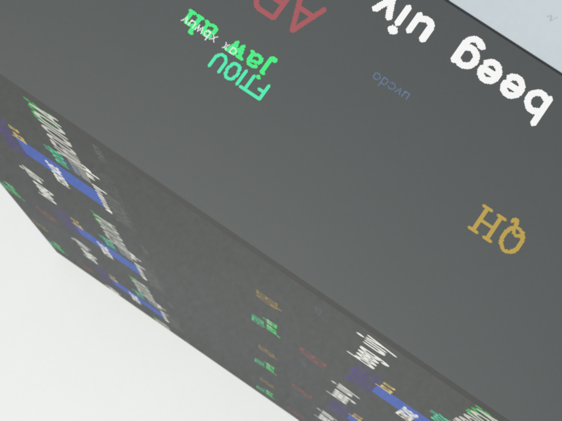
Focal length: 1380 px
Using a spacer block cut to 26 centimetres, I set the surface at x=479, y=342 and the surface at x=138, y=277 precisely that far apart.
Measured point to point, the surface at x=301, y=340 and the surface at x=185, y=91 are 10.7 centimetres apart.
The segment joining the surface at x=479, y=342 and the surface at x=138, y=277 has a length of 26 centimetres.
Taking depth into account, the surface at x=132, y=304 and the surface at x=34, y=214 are 12.2 centimetres apart.
